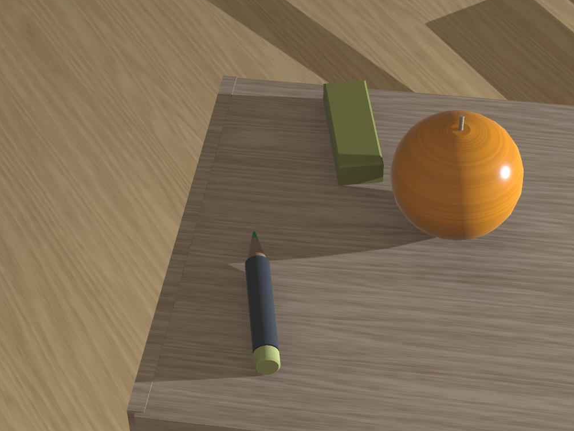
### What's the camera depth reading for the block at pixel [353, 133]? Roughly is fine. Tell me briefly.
I'd estimate 0.88 m.

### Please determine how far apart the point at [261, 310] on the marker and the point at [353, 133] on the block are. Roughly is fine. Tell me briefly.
Approximately 0.15 m.

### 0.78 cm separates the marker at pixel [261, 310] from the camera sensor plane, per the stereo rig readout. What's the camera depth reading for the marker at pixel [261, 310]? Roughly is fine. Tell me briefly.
0.78 cm can't be right. It looks like about 0.78 m.

